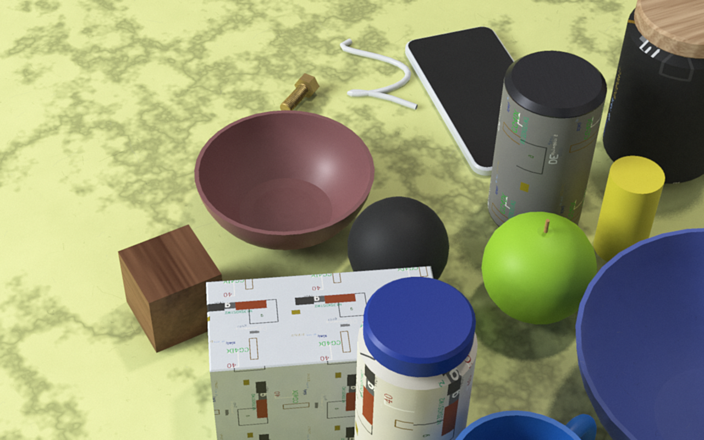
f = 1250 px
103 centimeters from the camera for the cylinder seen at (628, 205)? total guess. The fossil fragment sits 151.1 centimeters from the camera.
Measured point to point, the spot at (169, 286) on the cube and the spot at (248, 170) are 15.2 centimeters apart.
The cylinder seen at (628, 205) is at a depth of 81.4 centimeters.
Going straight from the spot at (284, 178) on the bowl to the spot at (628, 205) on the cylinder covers 24.6 centimeters.
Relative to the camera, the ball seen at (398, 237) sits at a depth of 78.5 centimeters.
